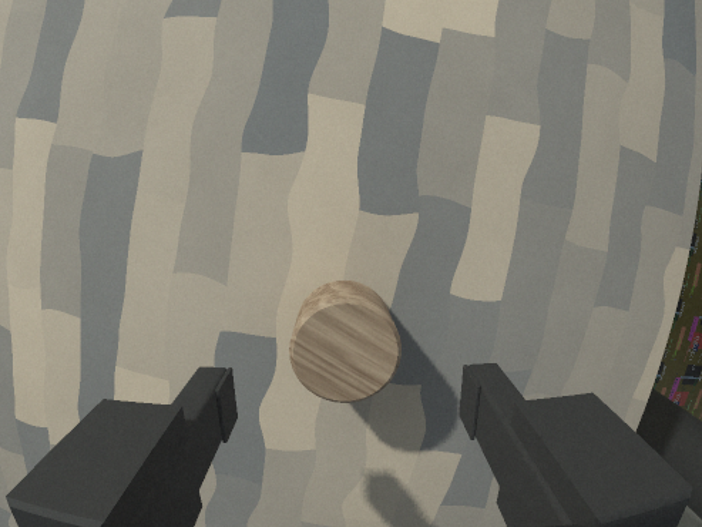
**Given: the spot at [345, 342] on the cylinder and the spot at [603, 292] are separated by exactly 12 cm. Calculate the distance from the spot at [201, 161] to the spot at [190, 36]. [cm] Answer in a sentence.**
The spot at [201, 161] and the spot at [190, 36] are 5.2cm apart.

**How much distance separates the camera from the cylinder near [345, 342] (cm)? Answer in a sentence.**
The camera is separated from the cylinder near [345, 342] by 14.2cm.

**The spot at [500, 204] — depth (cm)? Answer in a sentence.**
The spot at [500, 204] is at a depth of 16.9cm.

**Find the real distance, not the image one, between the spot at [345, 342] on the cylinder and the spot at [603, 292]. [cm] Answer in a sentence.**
Between the spot at [345, 342] on the cylinder and the spot at [603, 292], the distance is 12cm.

